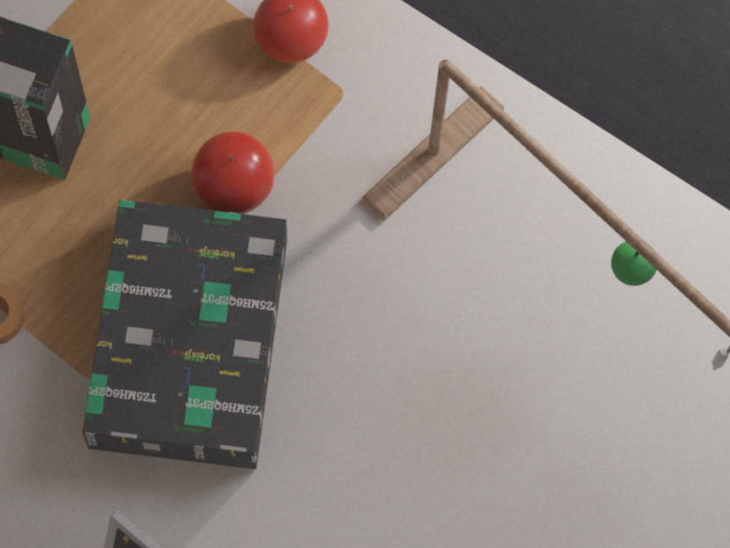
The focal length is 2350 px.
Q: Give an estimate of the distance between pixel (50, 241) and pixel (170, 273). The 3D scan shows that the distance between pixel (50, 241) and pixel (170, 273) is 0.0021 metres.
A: 0.0021 metres can't be right. It looks like about 0.14 metres.
